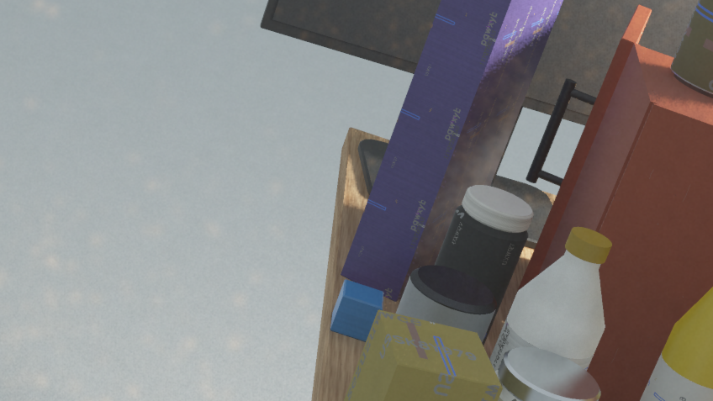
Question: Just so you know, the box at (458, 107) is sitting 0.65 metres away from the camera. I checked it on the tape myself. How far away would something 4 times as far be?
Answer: 2.6 metres.

